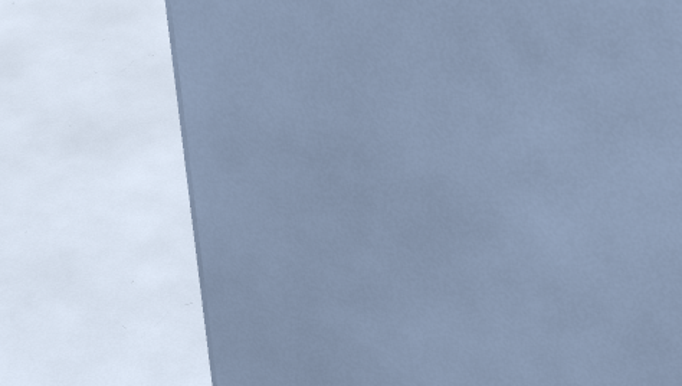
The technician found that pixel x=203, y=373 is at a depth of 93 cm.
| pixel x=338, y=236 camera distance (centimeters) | 61.5 |
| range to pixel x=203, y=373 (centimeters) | 93 |
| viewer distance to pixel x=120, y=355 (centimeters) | 94.4 |
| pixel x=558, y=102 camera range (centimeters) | 54.3 |
